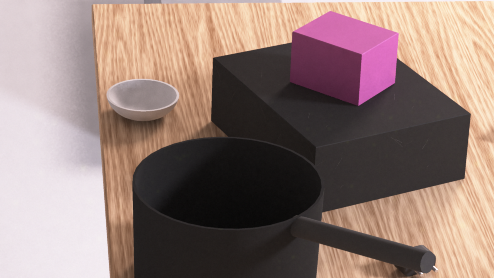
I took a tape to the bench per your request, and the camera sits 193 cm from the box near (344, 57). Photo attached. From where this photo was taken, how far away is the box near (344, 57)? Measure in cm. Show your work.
Depth ≈ 193.0 cm (given)
No estimate is needed, so the answer is 193.0 cm.
